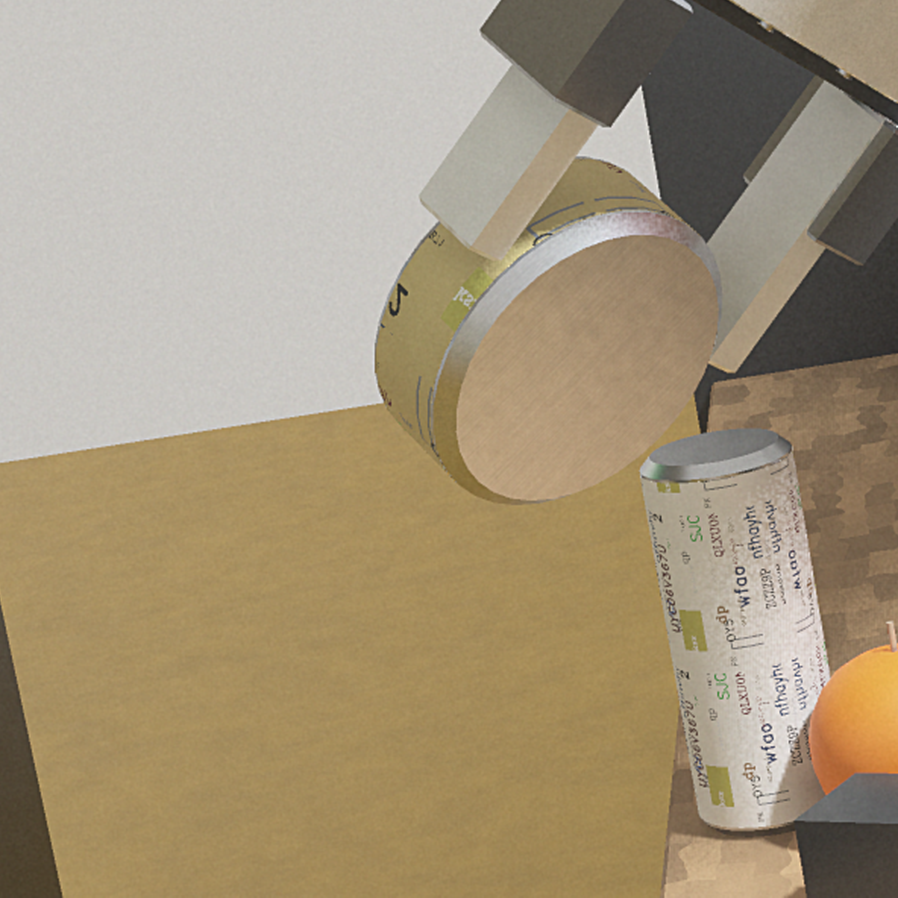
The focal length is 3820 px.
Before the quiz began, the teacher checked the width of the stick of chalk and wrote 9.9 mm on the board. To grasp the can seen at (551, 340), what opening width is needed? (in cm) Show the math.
Distance from the camera ≈ 92.5 cm
Opposite edges: (426, 452), (669, 208)
Span in the image = √((669 - 426)² + (452 - 208)²) = 344 px
Real span = distance from the camera × span in the image / focal length = 92.5 × 344 / 3820 = 8.3 cm
